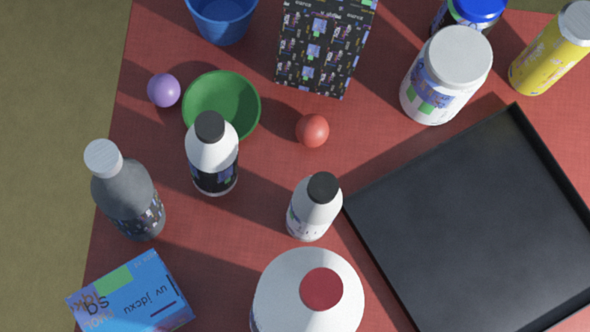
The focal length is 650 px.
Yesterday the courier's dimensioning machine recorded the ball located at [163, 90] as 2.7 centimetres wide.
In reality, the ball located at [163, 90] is 2.7 centimetres wide.
